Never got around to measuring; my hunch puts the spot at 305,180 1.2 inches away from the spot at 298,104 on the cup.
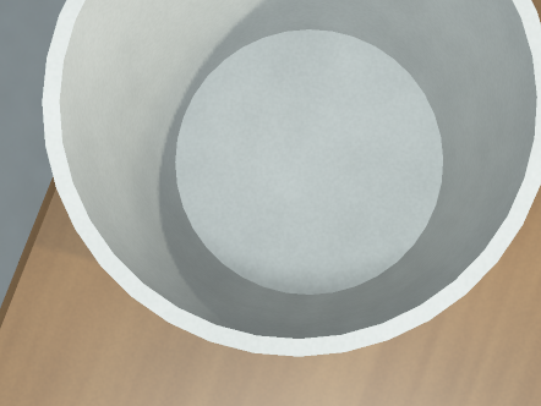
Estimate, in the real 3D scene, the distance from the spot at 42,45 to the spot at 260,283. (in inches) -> 35.1 inches.
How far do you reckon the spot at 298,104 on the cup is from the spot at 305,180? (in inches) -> 0.6 inches.
